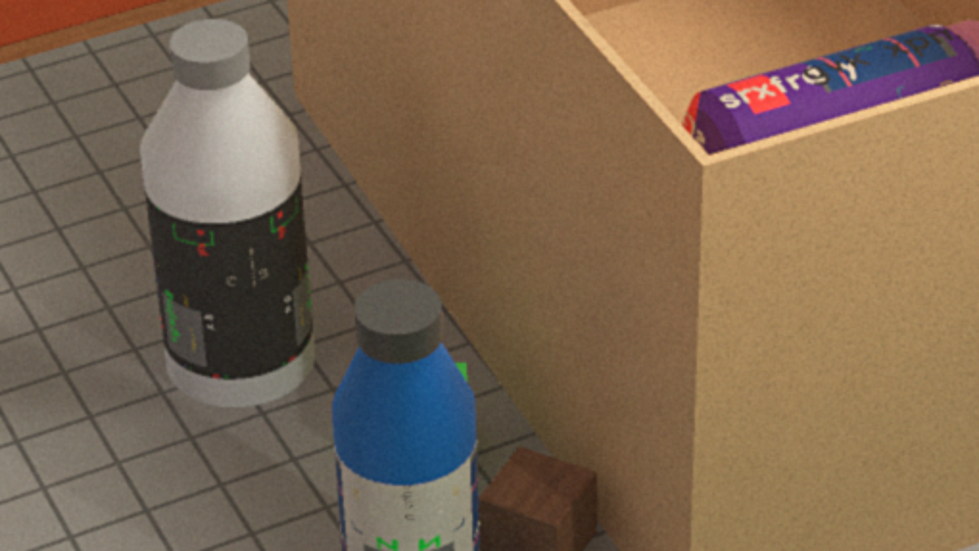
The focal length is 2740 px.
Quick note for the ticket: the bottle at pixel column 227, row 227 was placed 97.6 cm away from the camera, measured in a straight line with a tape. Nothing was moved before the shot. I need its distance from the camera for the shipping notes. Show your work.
Distance from the camera = 97.6 cm, as given
So the depth is 97.6 cm.
